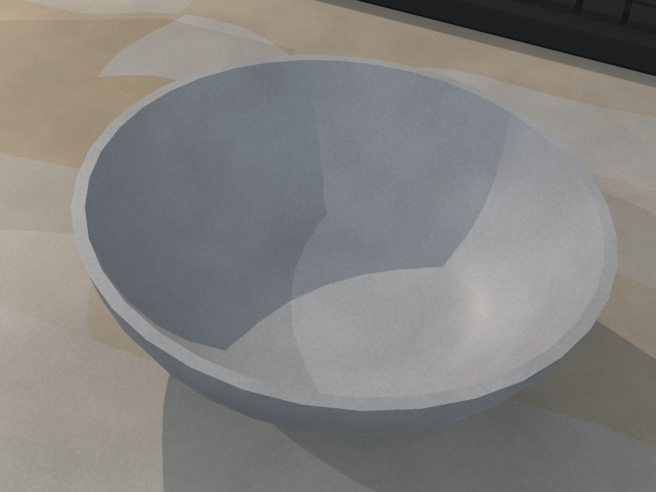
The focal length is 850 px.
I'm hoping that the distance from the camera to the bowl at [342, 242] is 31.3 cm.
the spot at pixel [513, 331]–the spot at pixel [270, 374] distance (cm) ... 6.1
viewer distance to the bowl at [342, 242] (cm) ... 24.4
